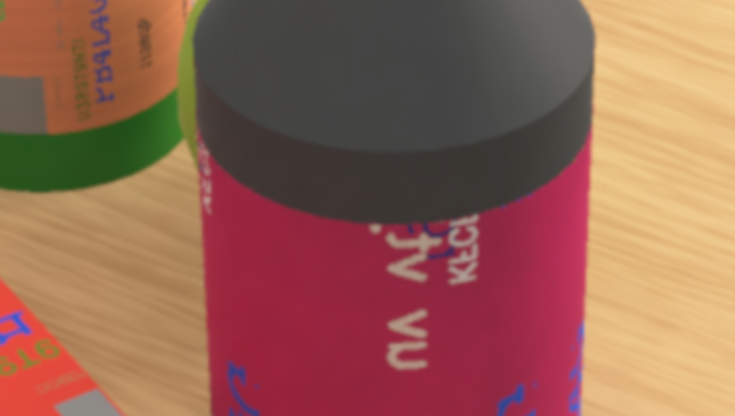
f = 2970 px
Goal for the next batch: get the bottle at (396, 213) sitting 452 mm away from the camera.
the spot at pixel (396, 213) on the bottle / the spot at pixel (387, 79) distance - 22 mm.
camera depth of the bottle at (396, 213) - 467 mm.
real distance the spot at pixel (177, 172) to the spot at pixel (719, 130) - 117 mm.
